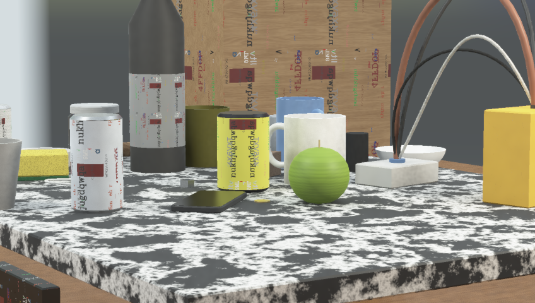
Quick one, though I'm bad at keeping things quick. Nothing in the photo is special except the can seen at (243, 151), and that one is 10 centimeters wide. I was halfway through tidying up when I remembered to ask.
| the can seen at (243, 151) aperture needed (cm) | 10 |
